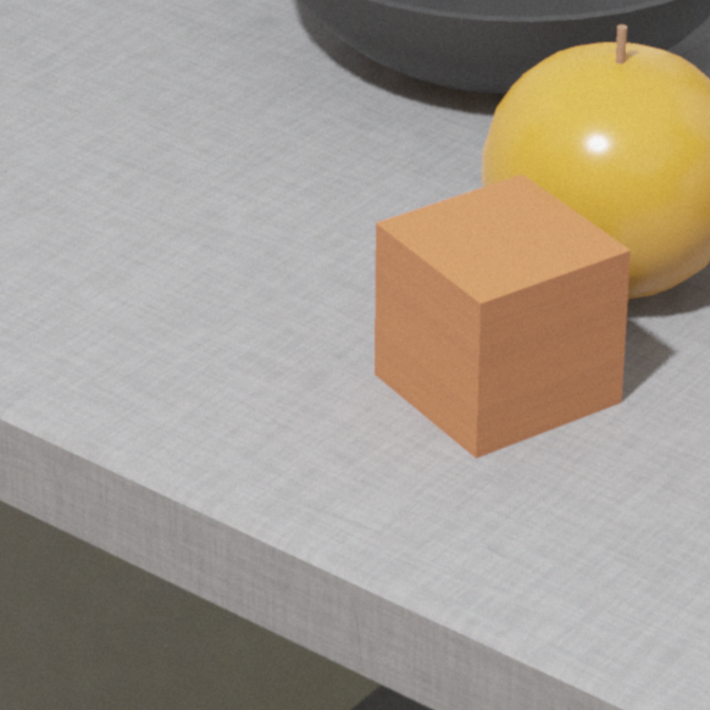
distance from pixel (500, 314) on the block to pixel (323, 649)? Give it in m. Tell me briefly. A straight line from pixel (500, 314) on the block to pixel (323, 649) would be 0.092m long.
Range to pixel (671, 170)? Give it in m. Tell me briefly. Pixel (671, 170) has a depth from the camera of 0.81m.
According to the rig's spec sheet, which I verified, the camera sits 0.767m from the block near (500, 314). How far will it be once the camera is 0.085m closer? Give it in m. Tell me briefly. It works out to 0.682m.
